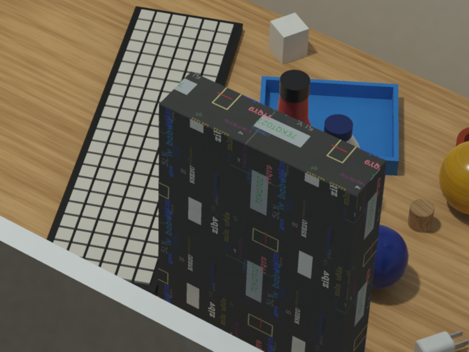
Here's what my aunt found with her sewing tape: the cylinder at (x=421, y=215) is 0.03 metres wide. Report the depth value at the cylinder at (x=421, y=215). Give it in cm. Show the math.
True size = 3.0 cm, as given
Endpoints: (408, 213), (433, 217)
Apparent size = sqrt((433 - 408)**2 + (217 - 213)**2) = 25 px
Focal length ~ 1990 px
Distance = focal length * true size / apparent size = 1990 * 3.0 / 25 = 238.8 cm
